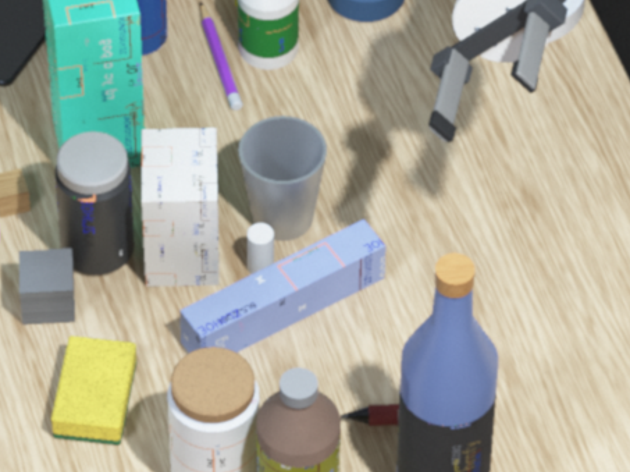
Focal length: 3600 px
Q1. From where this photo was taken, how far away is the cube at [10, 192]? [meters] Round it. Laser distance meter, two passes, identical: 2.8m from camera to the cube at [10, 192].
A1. 2.8m

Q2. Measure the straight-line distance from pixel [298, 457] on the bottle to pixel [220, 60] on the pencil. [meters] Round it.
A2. 0.5m

